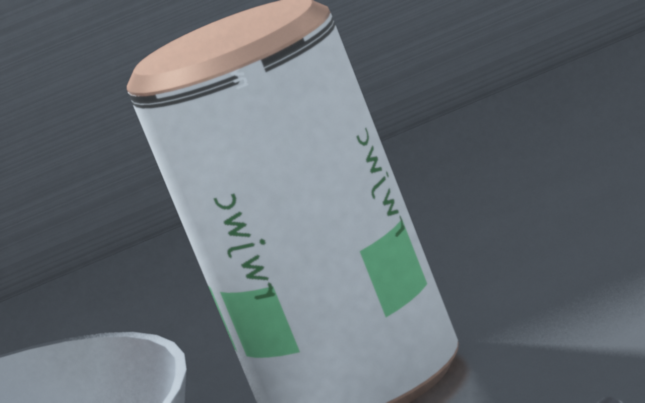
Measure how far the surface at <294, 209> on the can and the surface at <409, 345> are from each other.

0.057 m

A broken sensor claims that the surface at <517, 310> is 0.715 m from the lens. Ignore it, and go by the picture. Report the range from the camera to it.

0.759 m

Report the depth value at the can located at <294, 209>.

0.692 m

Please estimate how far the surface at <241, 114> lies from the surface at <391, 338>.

0.084 m

